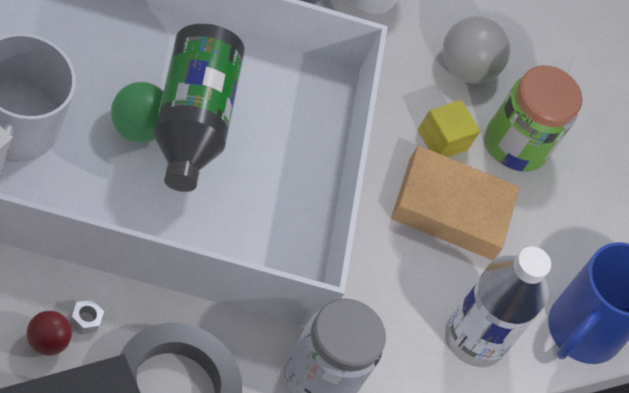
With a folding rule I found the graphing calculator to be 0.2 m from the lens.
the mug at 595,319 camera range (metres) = 2
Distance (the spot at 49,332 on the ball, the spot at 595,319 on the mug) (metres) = 0.5
